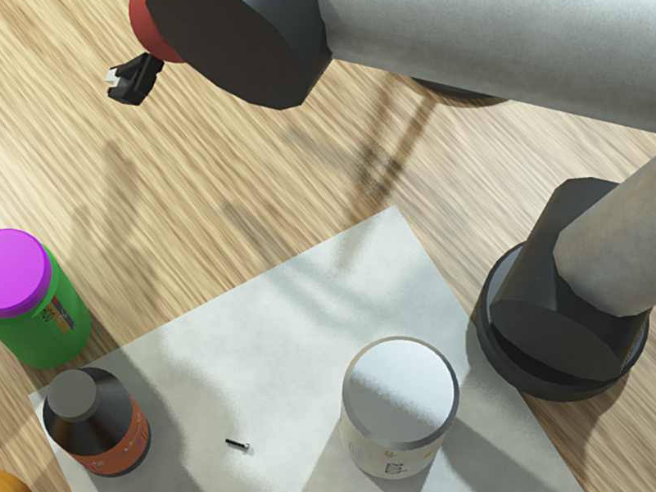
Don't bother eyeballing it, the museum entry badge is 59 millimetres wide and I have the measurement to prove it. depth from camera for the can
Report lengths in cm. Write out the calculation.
Physical span ~ 7.1 cm
Opposite edges: (343, 381), (447, 432)
Apparent span = sqrt((447 - 343)**2 + (432 - 381)**2) = 116 px
Focal length ~ 1010 px
Depth = focal length * physical span / apparent span = 1010 * 7.1 / 116 = 61.8 cm
